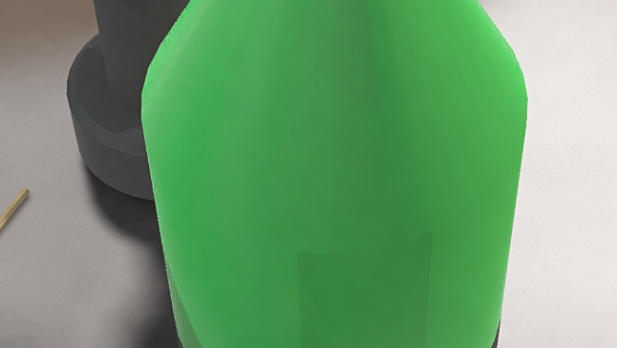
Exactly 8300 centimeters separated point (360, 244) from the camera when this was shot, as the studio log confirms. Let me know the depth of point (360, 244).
It looks closer to 32.4 centimeters, so I'd double-check that 8300 centimeters.
